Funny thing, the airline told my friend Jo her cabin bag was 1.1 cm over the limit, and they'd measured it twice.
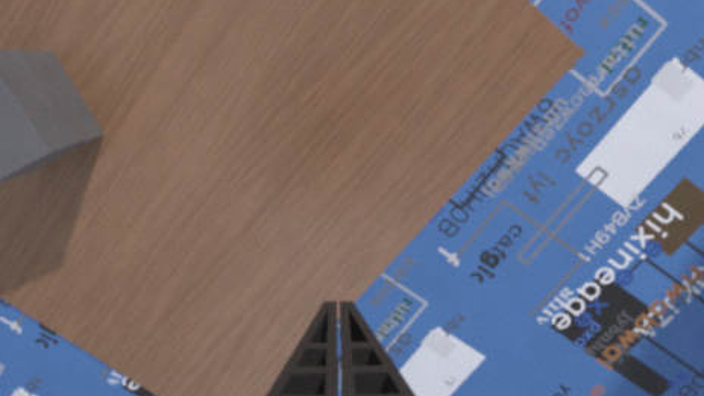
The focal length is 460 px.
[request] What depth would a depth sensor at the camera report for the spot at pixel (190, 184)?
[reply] approx. 20 cm
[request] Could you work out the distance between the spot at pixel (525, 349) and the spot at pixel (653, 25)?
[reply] approx. 16 cm
